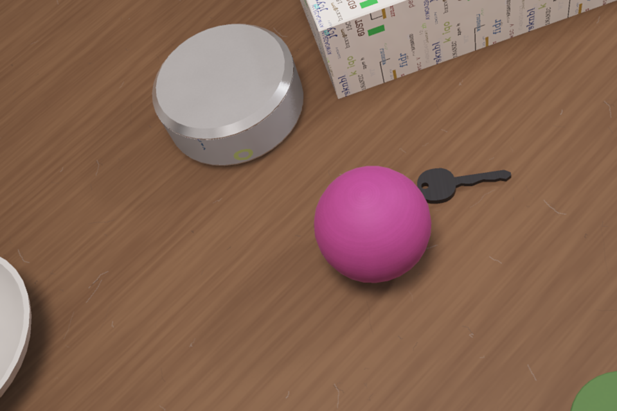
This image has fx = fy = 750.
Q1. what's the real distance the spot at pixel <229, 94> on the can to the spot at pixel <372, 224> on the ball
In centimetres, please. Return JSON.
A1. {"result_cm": 13.1}

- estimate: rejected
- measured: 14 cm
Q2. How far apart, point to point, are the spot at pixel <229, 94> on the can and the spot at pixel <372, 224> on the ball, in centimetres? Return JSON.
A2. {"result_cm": 14}

